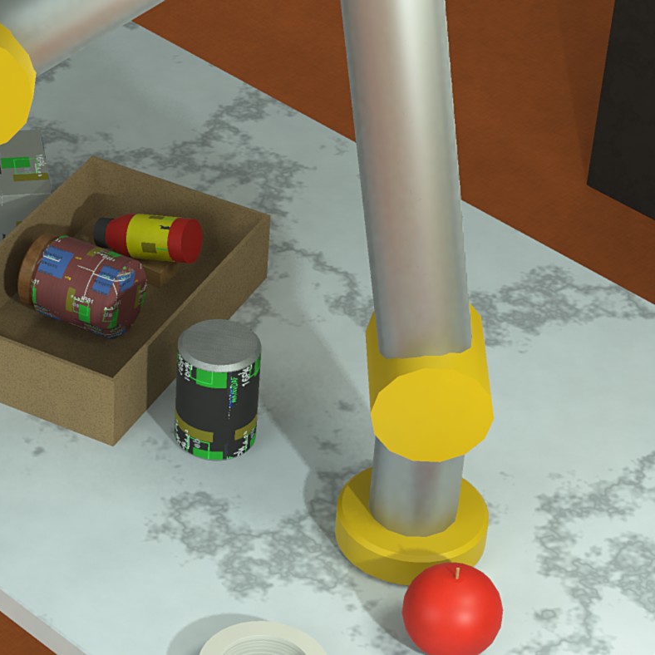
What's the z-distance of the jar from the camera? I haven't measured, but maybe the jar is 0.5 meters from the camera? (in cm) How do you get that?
Physical size ≈ 7.7 cm
Edge pixels: (67, 322), (96, 246)
Size in pixels = √((96 - 67)² + (322 - 246)²) = 81 px
Focal length ≈ 2540 px
Distance = focal length · physical size / size in pixels = 2540 · 7.7 / 81 = 241.5 cm
